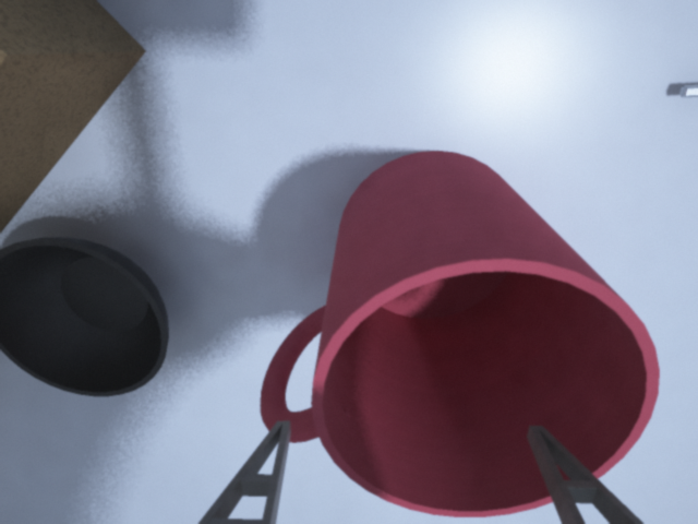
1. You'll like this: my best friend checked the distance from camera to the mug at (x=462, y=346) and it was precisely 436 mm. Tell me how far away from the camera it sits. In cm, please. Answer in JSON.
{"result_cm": 43.6}
